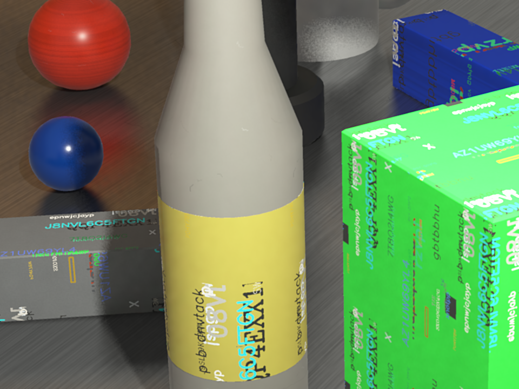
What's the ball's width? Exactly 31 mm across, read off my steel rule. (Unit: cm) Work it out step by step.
True span ≈ 3.1 cm (from the question)
So the width is 3.1 cm.
